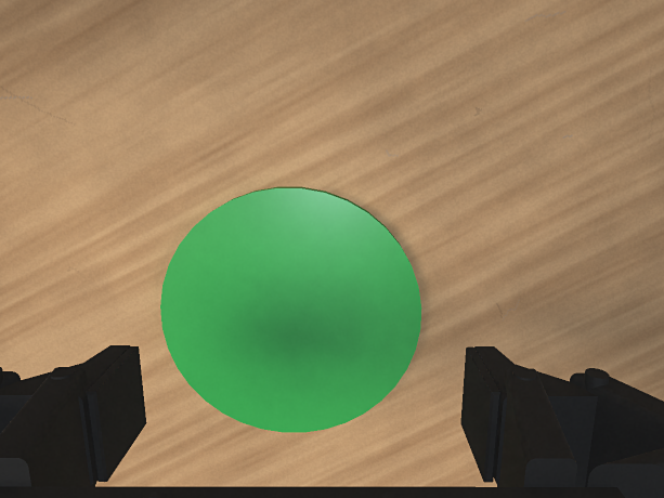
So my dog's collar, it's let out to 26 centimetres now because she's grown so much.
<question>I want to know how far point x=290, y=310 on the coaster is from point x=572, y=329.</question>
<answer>Estimated: 9.8 centimetres.</answer>
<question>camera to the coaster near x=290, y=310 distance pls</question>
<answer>It's roughly 16.5 centimetres from the lens.</answer>
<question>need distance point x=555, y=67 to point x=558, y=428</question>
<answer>Approximately 11.3 centimetres.</answer>
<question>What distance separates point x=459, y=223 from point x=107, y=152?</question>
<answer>About 11.5 centimetres, straight-line.</answer>
